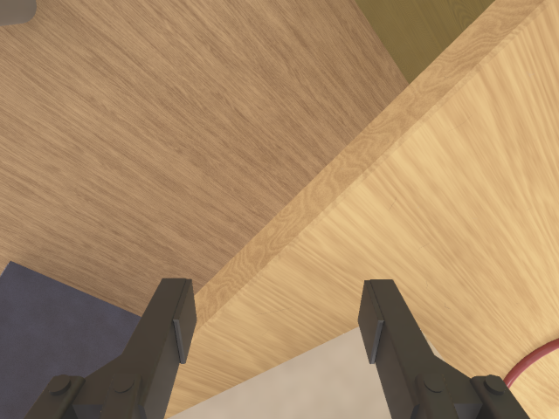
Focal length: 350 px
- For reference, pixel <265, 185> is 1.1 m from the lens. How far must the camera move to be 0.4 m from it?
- That would be 0.7 m.
